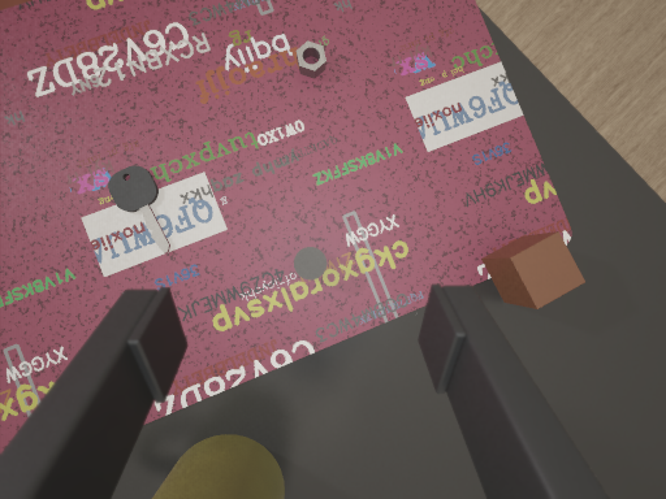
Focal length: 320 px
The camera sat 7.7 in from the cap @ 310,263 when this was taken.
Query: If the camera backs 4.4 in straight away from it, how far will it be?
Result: 12.1 in
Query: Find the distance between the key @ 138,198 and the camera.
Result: 8.1 in
